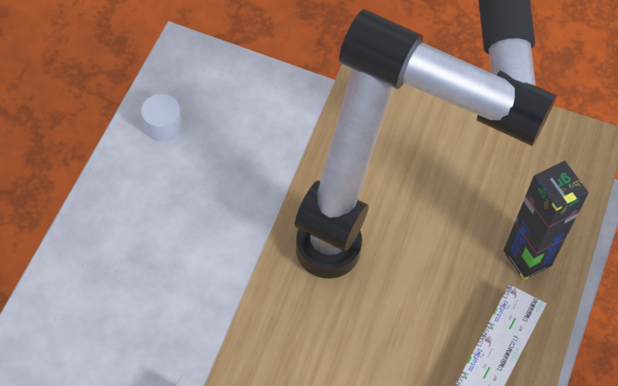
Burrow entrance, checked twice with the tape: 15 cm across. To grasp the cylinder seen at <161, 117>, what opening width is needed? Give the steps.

Depth ≈ 146.2 cm
Edges: (142, 120), (180, 115)
Size in the image = sqrt((180 - 142)^2 + (120 - 115)^2) = 38 px
Focal length ≈ 1190 px
Actual size = depth * size in the image / focal length = 146.2 * 38 / 1190 = 4.7 cm
